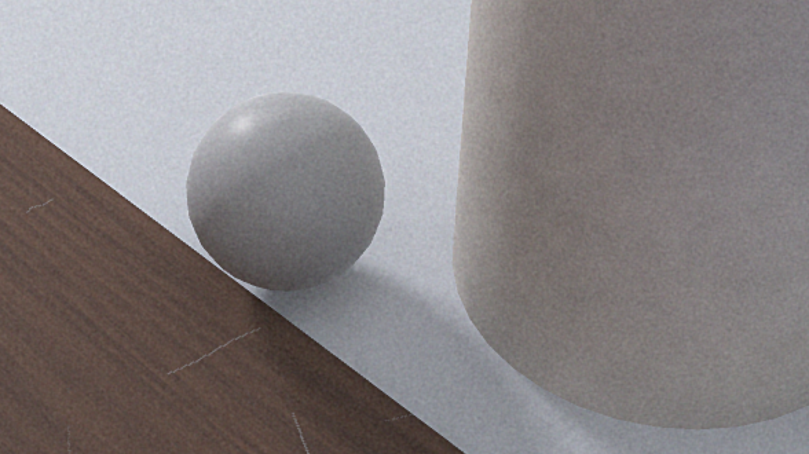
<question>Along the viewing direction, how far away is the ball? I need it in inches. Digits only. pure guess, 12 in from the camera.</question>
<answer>14.1</answer>
